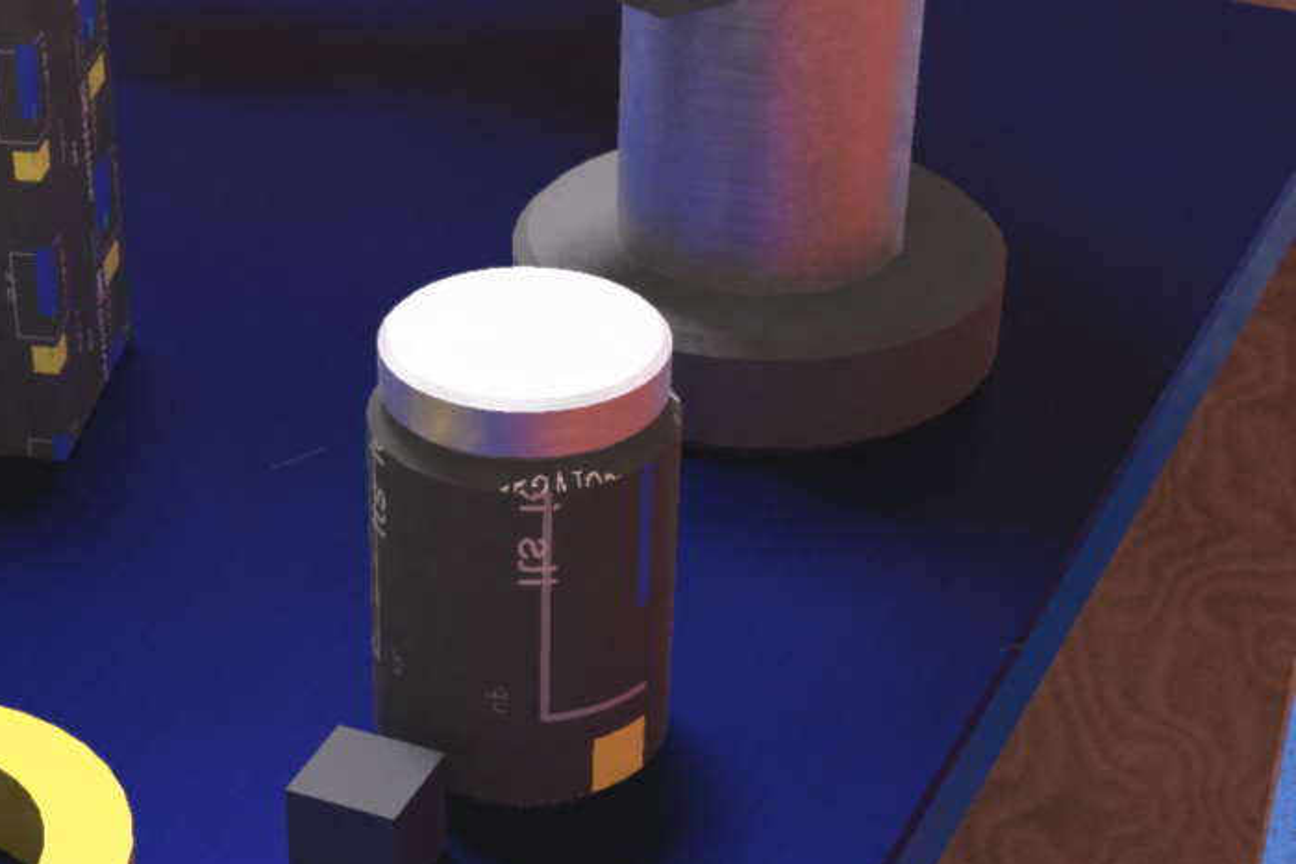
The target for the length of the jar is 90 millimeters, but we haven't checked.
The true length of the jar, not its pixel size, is 121 millimeters.
